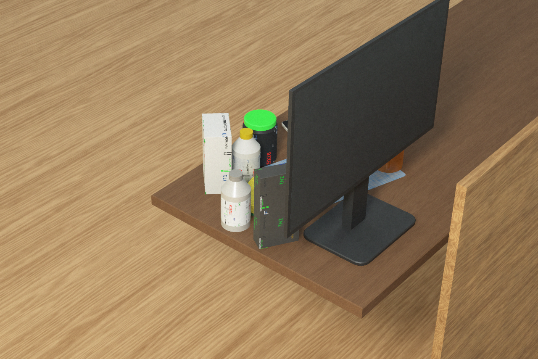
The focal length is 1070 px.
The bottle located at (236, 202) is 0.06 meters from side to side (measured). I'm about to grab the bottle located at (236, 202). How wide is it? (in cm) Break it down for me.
Actual size ≈ 6.0 cm (your figure)
No estimate is needed, so the answer is 6.0 cm.
